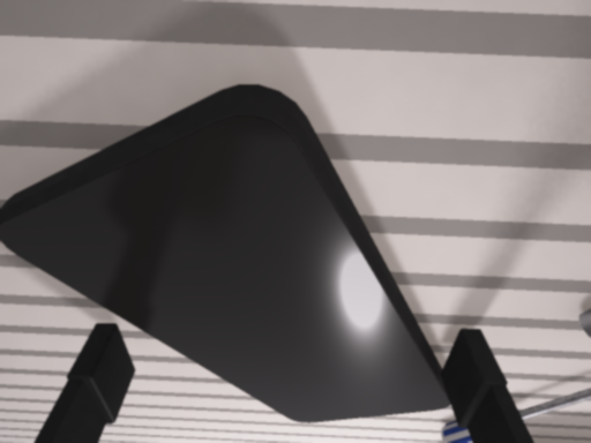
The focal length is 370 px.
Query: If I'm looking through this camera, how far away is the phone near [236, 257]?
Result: About 8.4 centimeters.
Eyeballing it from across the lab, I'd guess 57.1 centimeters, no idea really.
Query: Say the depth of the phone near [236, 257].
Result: About 8.4 centimeters.
